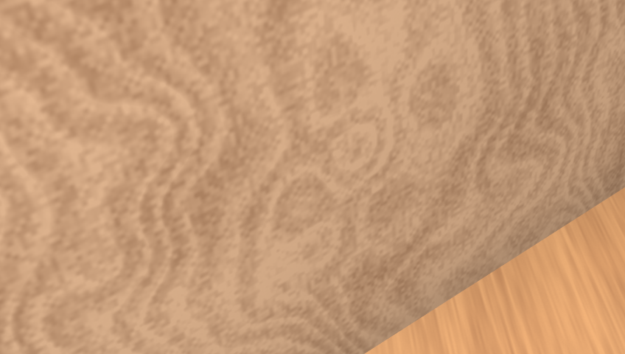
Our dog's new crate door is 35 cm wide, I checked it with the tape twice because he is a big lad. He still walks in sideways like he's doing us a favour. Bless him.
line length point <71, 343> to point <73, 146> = 7 cm
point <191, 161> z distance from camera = 23.8 cm
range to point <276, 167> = 26 cm
